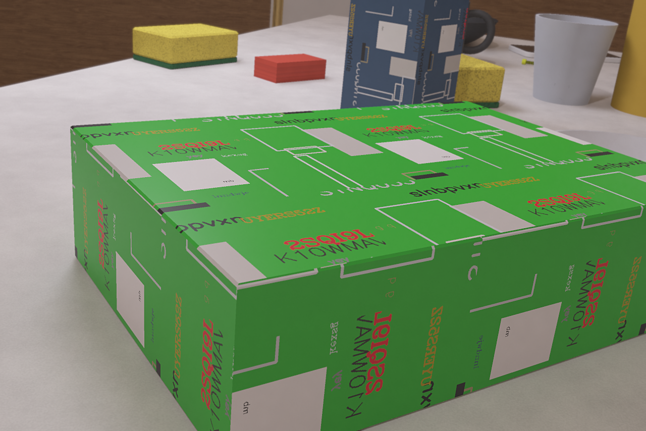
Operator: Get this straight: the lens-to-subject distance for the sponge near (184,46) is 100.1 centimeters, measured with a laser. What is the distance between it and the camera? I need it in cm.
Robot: 100.1 centimeters
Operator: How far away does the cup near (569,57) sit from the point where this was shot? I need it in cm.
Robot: 97.1 centimeters
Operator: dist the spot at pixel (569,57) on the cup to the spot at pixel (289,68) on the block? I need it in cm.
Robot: 36.5 centimeters
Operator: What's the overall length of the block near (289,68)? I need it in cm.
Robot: 9.9 centimeters
